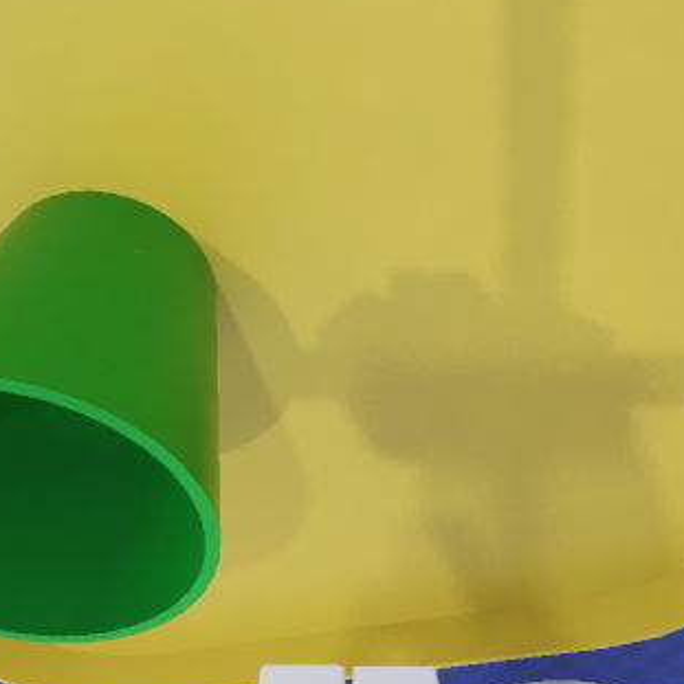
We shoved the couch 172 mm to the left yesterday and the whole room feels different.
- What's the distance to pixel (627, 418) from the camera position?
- 269 mm
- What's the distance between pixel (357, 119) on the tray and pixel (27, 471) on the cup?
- 120 mm
